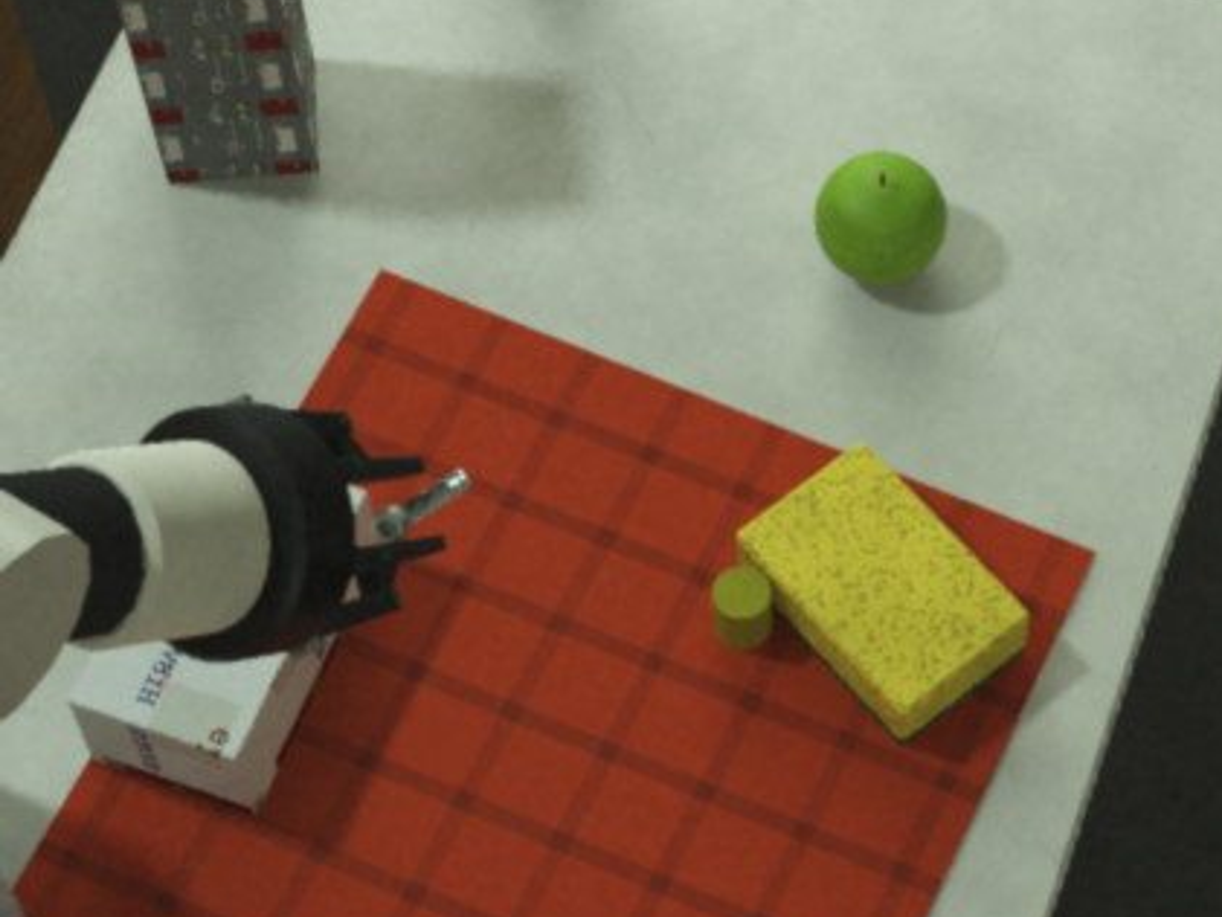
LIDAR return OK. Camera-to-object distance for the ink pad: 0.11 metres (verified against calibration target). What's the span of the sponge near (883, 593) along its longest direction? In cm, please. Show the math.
Depth: about 153.8 cm
Edge pixels: (792, 494), (973, 690)
Size in the image = sqrt((973 - 792)^2 + (690 - 494)^2) = 267 px
Focal length: about 3640 px
Actual size = depth * size in the image / focal length = 153.8 * 267 / 3640 = 11.3 cm
